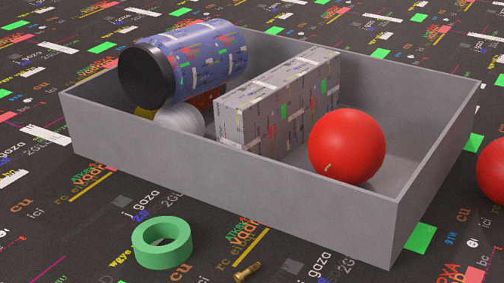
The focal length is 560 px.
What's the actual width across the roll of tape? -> Approximately 4.8 centimetres.
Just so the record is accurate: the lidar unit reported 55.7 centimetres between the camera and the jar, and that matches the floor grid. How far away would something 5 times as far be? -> That would be 278.5 centimetres.
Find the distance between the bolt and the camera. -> The depth is 47 centimetres.
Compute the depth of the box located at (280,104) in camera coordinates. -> It's 57.8 centimetres away.
